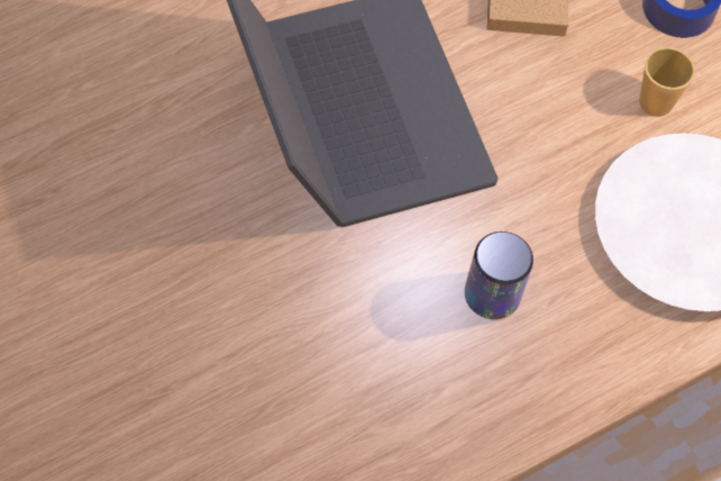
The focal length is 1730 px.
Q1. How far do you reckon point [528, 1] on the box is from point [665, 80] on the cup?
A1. Roughly 0.22 m.

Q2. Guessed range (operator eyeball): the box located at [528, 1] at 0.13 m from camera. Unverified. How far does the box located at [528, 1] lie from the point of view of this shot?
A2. Roughly 2.42 m.

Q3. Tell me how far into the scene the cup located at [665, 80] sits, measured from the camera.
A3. Roughly 2.38 m.

